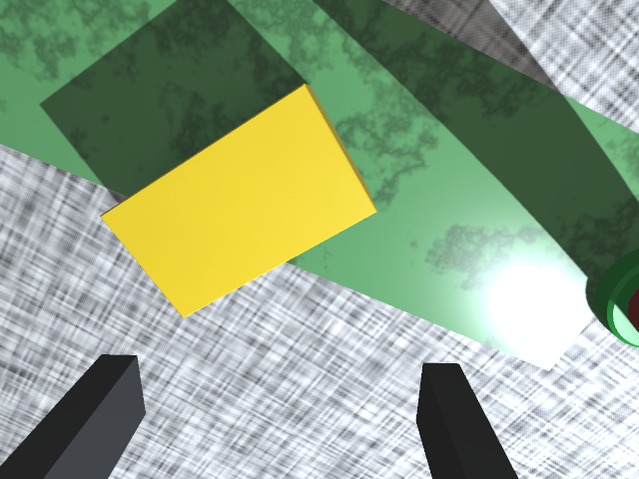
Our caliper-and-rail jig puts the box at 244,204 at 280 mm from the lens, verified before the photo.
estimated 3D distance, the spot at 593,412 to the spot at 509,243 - 251 mm
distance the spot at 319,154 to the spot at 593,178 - 275 mm
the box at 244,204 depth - 280 mm
